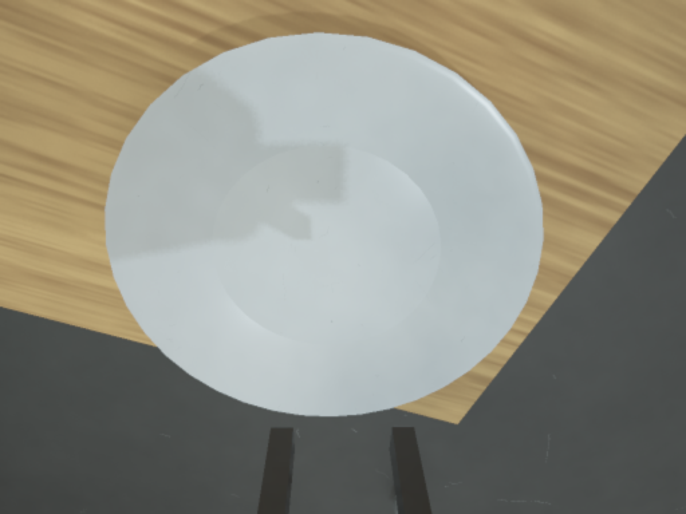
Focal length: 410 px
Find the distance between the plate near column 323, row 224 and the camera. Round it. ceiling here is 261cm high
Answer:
It's roughly 20cm from the lens.
